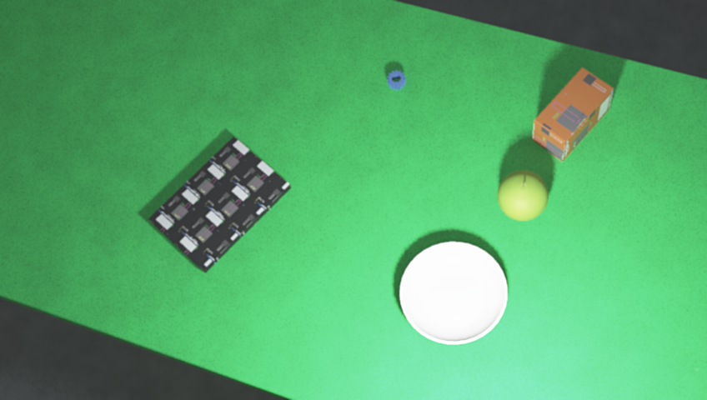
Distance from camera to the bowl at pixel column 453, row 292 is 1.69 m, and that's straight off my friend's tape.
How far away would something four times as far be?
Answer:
6.76 m
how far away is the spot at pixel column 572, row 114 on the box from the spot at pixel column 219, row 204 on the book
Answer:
~0.6 m
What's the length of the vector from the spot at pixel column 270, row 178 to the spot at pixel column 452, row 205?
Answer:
~0.31 m
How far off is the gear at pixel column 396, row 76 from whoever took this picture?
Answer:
~1.85 m
